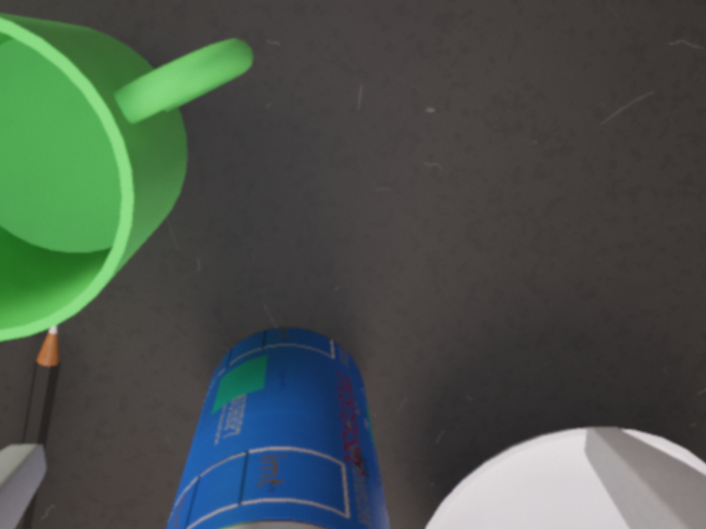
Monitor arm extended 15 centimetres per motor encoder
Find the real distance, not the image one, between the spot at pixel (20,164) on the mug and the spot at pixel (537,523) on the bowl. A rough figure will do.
27 centimetres.
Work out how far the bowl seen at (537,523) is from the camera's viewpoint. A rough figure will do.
30 centimetres.
